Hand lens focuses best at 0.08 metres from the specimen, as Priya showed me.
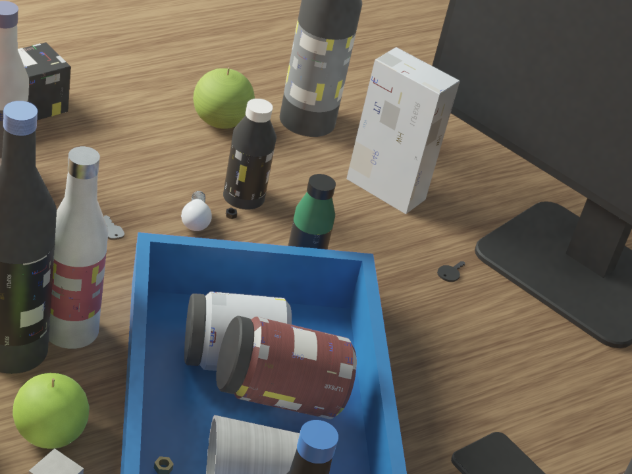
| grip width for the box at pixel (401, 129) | 0.1 metres. |
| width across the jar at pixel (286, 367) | 0.08 metres. |
